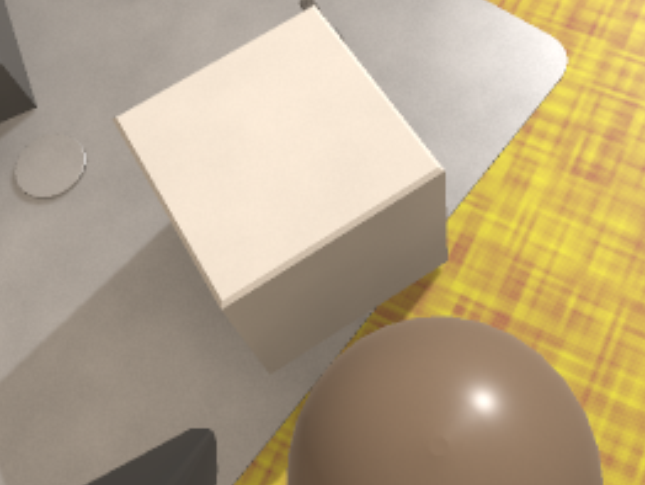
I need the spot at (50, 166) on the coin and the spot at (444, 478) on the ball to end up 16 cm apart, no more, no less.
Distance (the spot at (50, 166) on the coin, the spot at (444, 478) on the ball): 16.8 cm.
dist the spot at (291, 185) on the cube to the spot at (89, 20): 13.9 cm.
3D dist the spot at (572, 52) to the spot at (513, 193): 5.3 cm.
